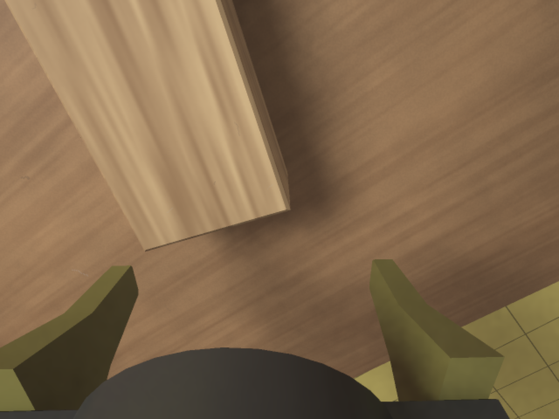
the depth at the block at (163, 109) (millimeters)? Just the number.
114
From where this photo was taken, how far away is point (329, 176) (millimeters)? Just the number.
173
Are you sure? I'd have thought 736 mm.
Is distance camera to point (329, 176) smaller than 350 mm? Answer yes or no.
Yes
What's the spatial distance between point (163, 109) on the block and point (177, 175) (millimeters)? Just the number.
22
